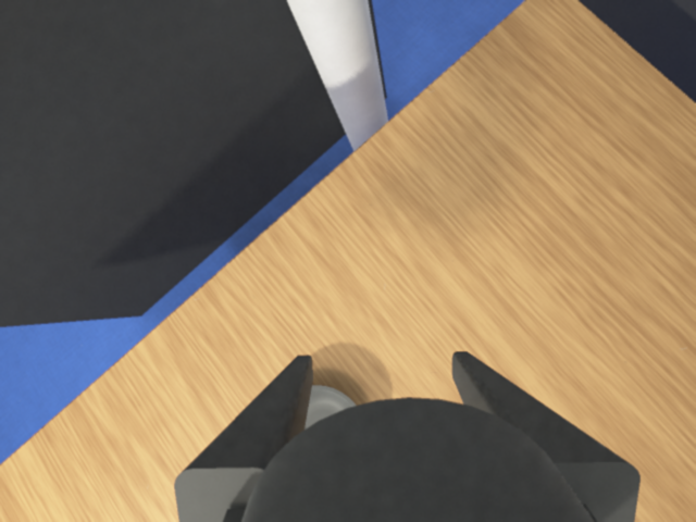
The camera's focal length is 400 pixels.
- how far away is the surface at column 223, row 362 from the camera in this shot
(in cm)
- 38.8 cm
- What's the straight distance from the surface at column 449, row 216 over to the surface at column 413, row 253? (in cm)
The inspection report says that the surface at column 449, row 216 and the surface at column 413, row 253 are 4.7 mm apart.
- That 4.7 mm doesn't fit this picture. I'd estimate 4.7 cm.
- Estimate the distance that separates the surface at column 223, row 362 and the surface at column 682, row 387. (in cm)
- 39.6 cm
